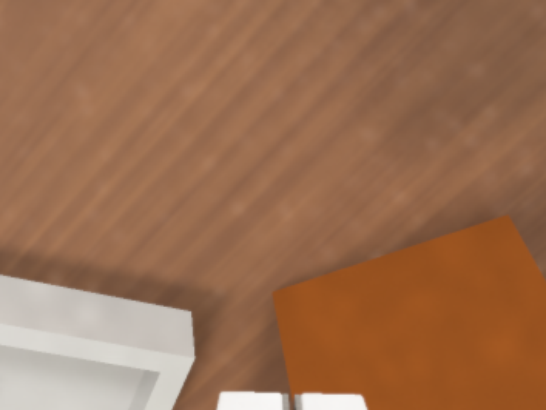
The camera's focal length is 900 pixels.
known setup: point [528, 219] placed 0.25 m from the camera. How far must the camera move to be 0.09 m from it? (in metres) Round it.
0.16 m
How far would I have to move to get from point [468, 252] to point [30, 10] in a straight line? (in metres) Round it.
around 0.13 m
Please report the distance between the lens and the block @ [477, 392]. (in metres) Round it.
around 0.21 m
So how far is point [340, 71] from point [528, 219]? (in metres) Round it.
around 0.07 m
